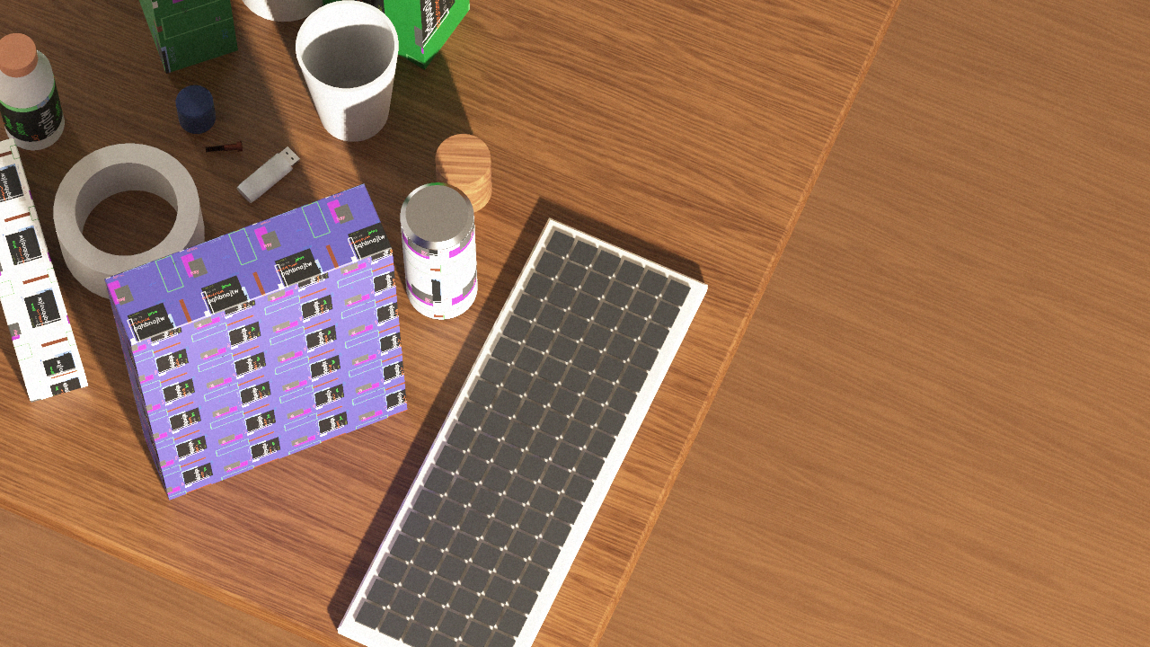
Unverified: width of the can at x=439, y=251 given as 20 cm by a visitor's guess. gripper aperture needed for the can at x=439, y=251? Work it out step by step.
Depth ≈ 298.1 cm
Edges: (403, 253), (475, 249)
Apparent span = √((475 − 403)² + (253 − 249)²) = 72 px
Focal length ≈ 4140 px
Real span = depth × apparent span / focal length = 298.1 × 72 / 4140 = 5.2 cm
